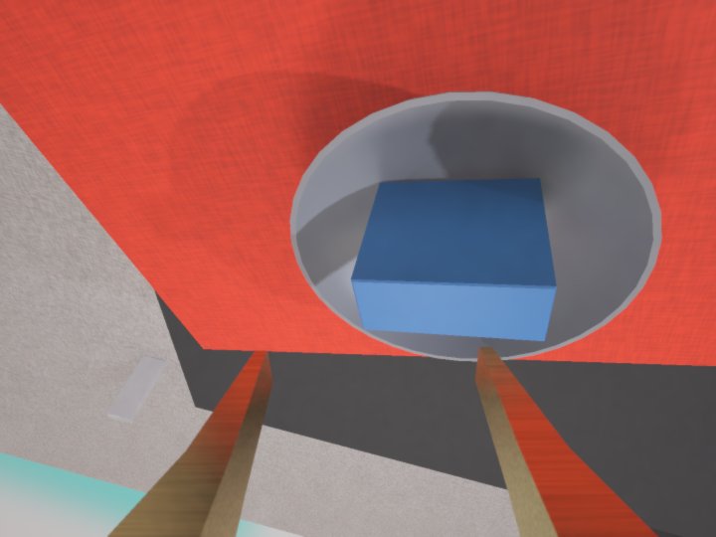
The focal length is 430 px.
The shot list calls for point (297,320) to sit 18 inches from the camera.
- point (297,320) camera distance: 14.4 inches
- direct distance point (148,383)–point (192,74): 75.5 inches
